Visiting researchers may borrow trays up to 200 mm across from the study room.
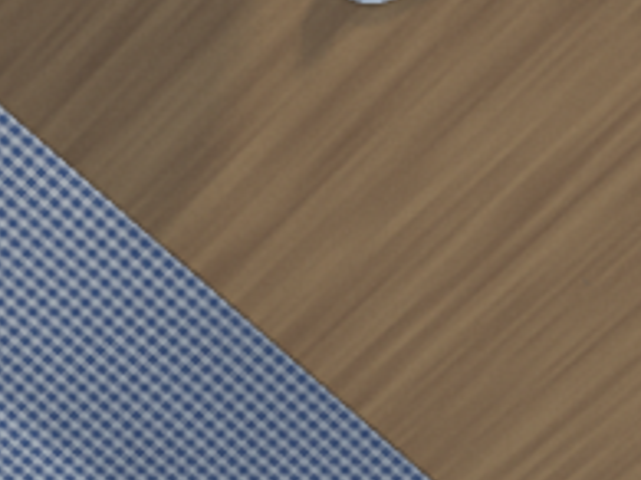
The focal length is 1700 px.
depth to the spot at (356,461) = 1363 mm
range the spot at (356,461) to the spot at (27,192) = 333 mm
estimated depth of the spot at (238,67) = 439 mm
